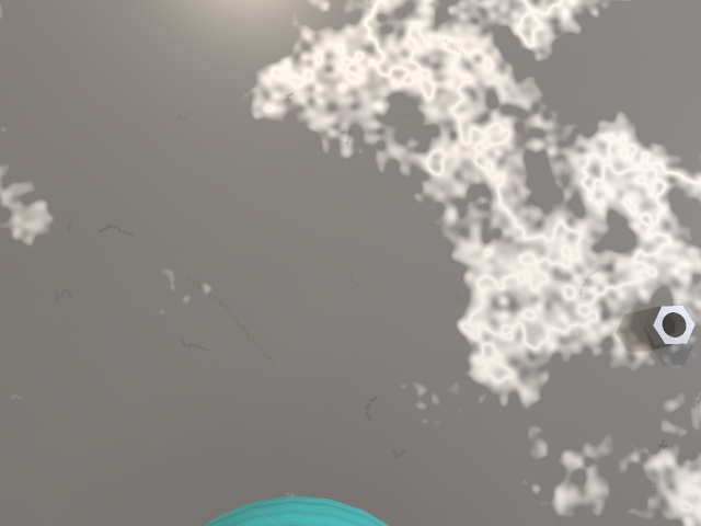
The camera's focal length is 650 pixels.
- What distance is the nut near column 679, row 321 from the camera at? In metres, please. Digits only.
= 0.17
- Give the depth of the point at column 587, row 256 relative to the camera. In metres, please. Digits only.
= 0.17
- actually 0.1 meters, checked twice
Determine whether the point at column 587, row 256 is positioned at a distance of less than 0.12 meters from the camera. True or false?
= True.
